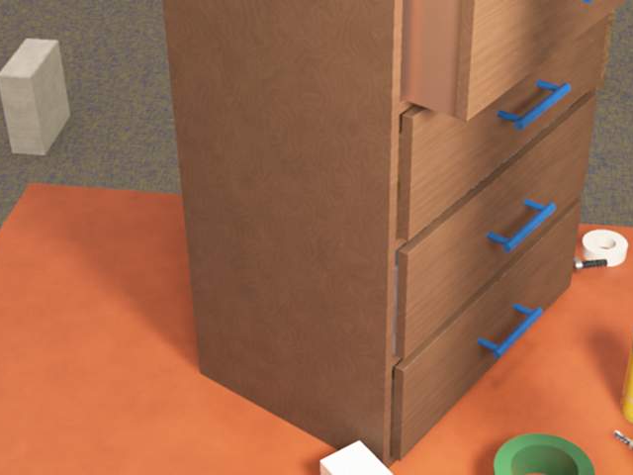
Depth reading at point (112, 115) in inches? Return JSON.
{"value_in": 147.3}
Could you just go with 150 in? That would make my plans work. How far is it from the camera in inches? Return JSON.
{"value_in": 147.3}
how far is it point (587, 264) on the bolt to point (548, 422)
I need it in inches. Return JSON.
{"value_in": 12.5}
